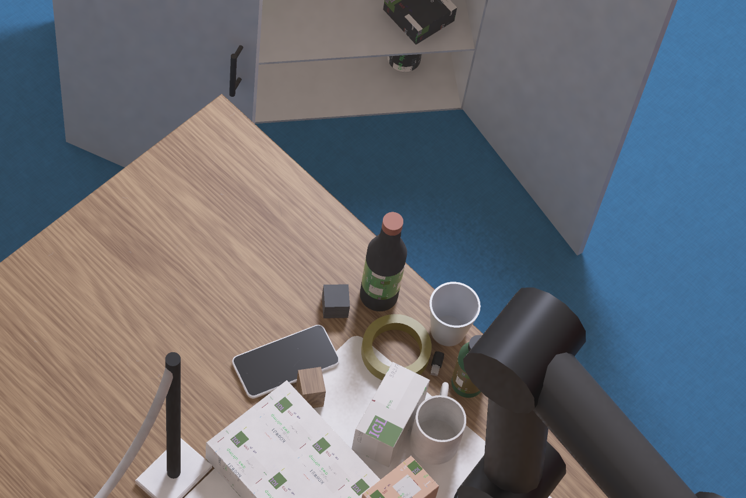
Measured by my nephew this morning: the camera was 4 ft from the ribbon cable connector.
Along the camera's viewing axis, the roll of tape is 9.8 ft out.
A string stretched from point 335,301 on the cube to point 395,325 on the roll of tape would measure 0.3 ft.
